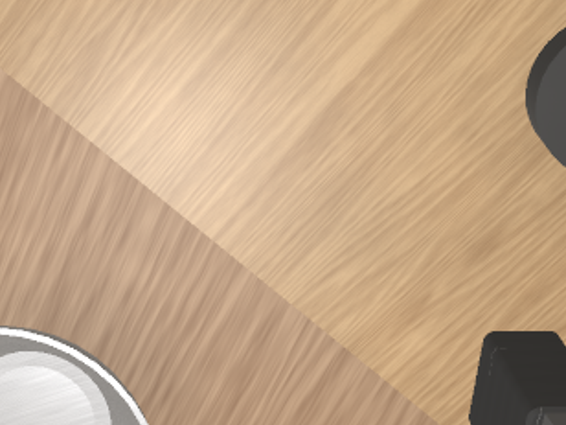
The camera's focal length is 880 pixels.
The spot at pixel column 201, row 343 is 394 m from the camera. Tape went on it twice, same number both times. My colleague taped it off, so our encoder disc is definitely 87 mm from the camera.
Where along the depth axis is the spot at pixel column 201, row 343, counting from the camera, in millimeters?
394 m can't be right. It looks like about 394 mm.
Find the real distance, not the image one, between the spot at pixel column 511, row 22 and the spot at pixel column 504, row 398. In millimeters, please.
247 mm
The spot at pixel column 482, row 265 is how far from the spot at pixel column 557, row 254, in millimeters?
29 mm
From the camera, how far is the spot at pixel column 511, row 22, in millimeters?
336 mm
